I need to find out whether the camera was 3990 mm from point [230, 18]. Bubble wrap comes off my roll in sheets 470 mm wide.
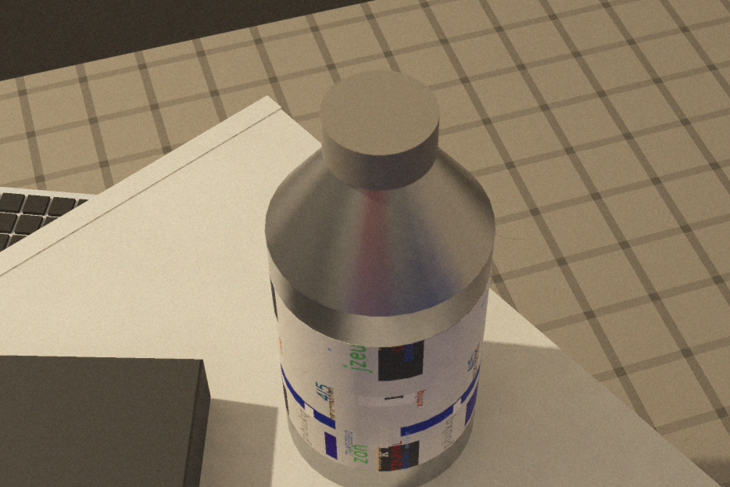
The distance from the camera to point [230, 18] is 2285 mm.
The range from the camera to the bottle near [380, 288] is 315 mm.
